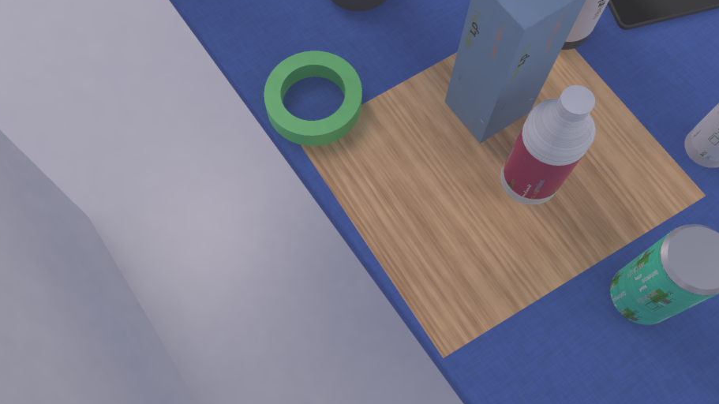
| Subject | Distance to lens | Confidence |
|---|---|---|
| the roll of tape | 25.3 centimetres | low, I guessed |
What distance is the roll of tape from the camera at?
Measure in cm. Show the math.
True size ≈ 11.2 cm
Endpoints: (264, 98), (361, 98)
Size in the image = 361 − 264 = 97 px
Focal length ≈ 630 px
Depth = focal length × true size ÷ size in the image = 630 × 11.2 ÷ 97 = 72.7 cm
